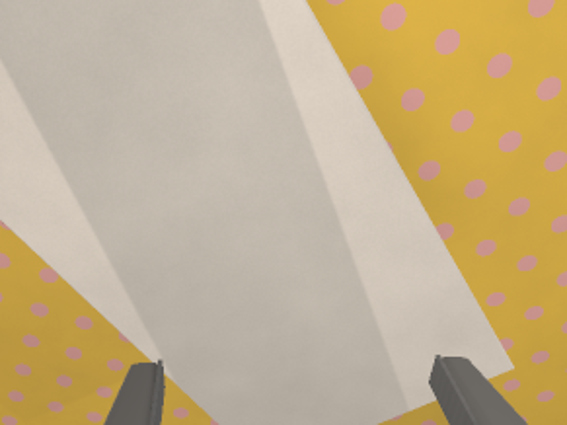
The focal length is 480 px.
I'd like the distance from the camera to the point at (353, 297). 17 cm
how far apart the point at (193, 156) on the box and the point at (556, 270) 24.6 cm
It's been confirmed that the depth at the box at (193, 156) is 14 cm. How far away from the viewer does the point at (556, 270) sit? 30.1 cm
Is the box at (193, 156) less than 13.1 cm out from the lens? No
